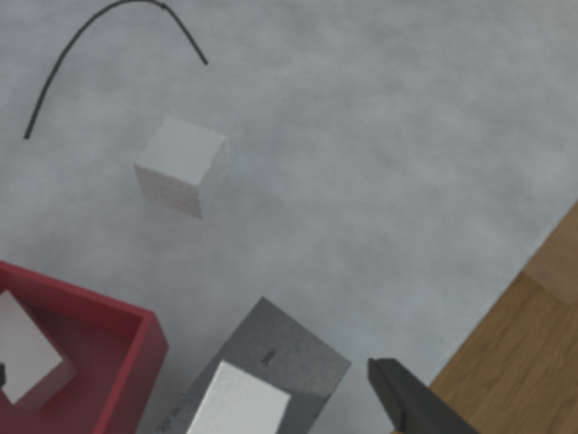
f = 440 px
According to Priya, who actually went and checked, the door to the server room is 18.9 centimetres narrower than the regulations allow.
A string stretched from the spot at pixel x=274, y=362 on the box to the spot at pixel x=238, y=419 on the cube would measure 5.4 centimetres.
